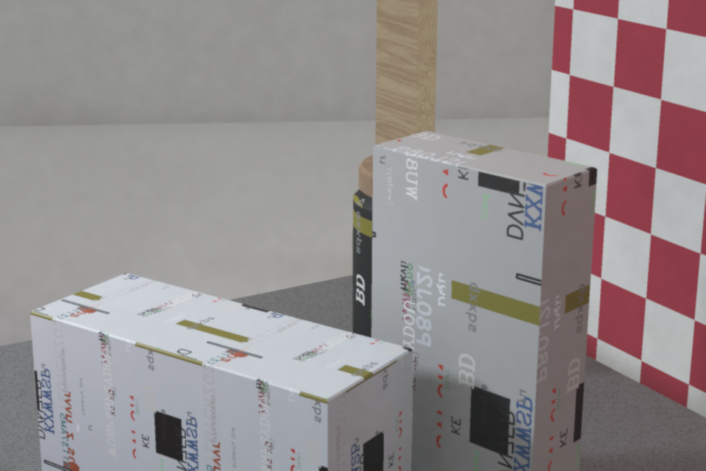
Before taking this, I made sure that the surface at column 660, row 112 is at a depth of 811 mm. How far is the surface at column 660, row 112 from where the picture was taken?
811 mm
